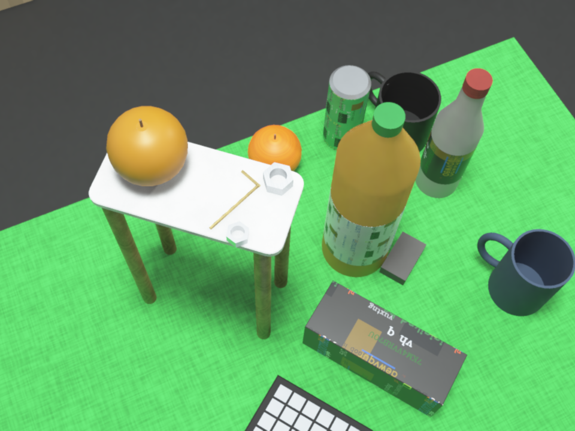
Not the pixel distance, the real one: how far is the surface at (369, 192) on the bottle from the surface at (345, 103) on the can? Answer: 0.218 m
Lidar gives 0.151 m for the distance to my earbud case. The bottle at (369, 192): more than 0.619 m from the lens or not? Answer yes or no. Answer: yes
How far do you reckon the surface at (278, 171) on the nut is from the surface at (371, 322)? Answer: 0.257 m
